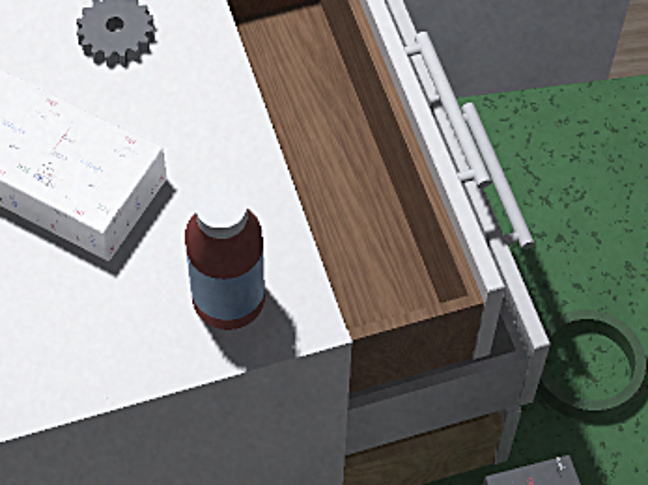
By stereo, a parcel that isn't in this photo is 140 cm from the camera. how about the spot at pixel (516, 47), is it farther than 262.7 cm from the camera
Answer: No
